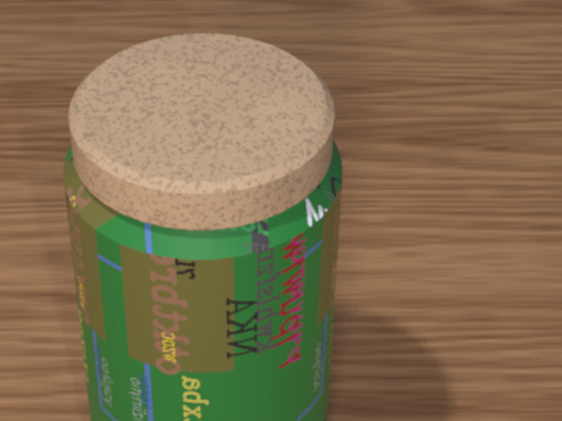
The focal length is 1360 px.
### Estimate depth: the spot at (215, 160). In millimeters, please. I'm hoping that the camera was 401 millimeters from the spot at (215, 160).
Depth: 320 millimeters.

